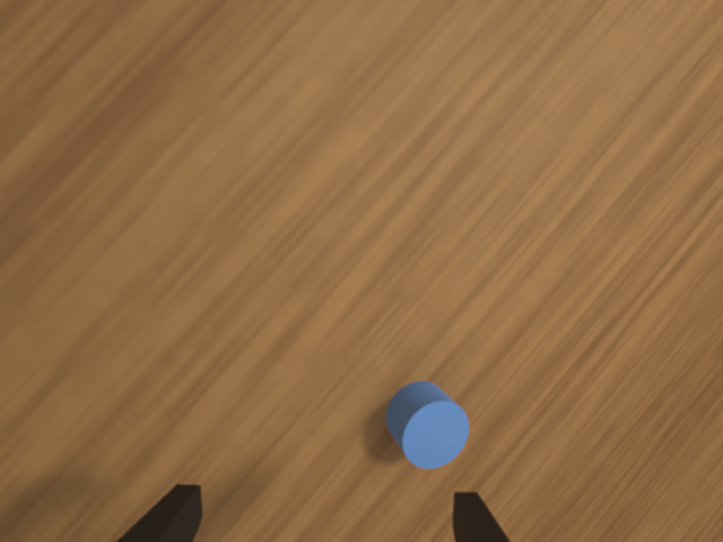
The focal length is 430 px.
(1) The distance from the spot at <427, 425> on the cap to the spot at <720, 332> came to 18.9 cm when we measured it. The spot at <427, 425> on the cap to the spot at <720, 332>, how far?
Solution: 18.9 cm
